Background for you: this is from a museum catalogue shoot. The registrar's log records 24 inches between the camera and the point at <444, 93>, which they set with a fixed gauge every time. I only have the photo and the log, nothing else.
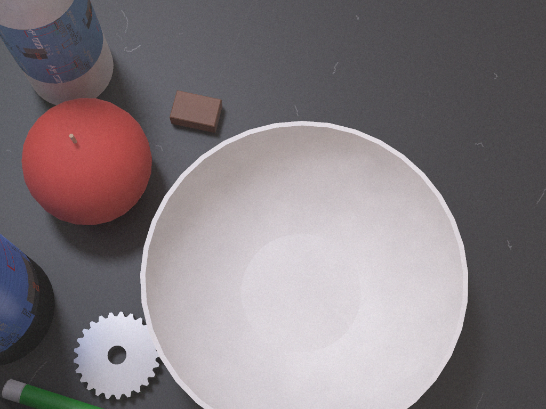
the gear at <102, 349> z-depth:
22 inches
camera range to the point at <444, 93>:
24 inches
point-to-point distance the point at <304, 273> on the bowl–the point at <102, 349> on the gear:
5 inches
